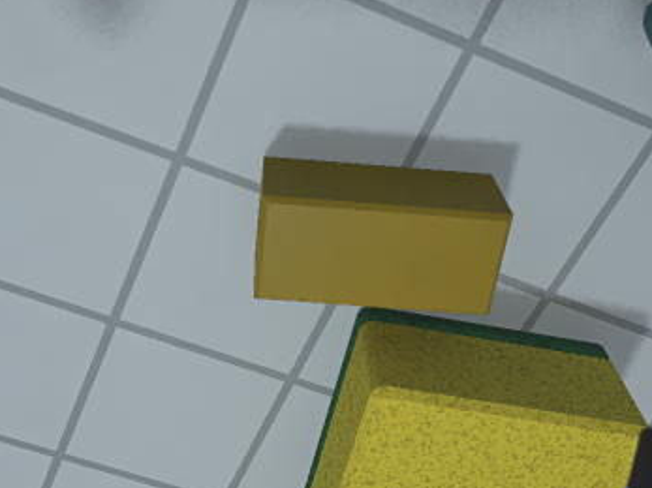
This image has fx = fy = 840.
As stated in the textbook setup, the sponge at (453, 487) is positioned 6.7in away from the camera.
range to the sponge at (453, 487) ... 6.7in
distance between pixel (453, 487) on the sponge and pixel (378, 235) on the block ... 2.2in
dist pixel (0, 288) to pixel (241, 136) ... 2.4in
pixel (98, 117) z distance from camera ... 6.1in
